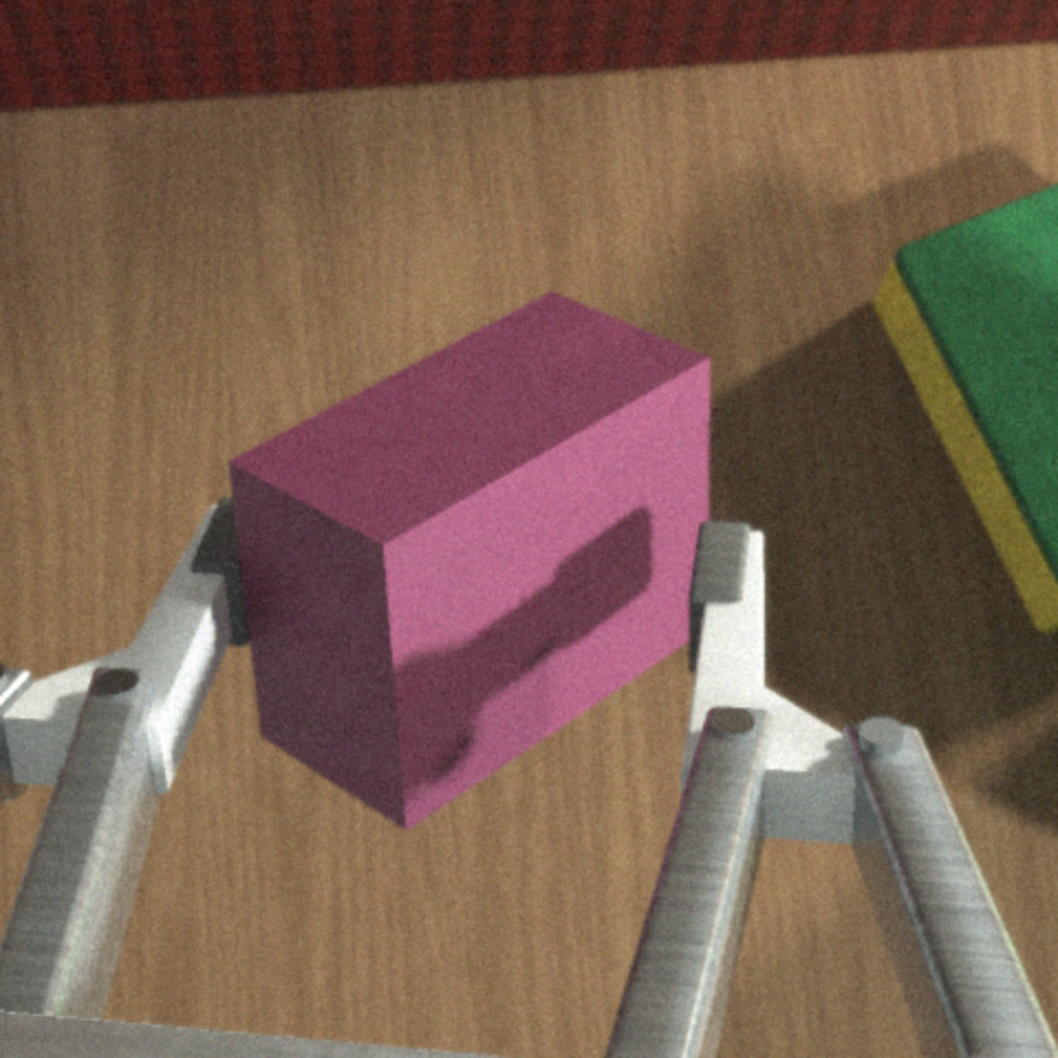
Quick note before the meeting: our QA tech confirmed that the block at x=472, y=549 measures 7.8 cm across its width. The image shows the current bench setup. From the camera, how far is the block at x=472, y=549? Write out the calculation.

Real size ≈ 7.8 cm (as stated)
Endpoints: (254, 678), (708, 440)
Apparent size = √((708 − 254)² + (678 − 440)²) = 513 px
Focal length ≈ 2430 px
Distance from the camera = focal length × real size ÷ apparent size = 2430 × 7.8 ÷ 513 = 36.9 cm
